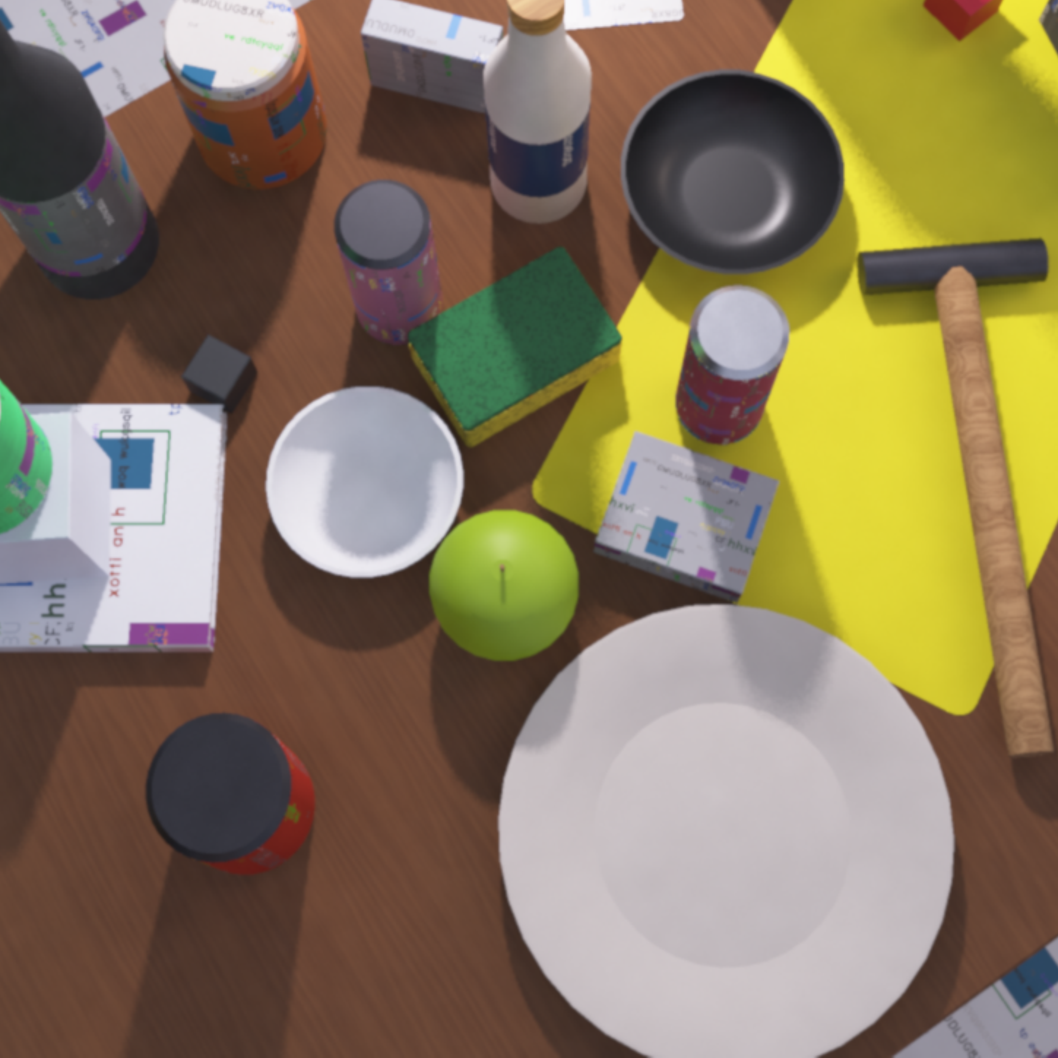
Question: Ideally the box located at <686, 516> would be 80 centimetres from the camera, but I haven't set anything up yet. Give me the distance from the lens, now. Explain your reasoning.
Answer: True span ≈ 8.6 cm
Edges: (614, 491), (757, 541)
Span in pixels = √((757 − 614)² + (541 − 491)²) = 151 px
Focal length ≈ 1880 px
Depth = focal length × true span / span in pixels = 1880 × 8.6 / 151 = 107.1 cm
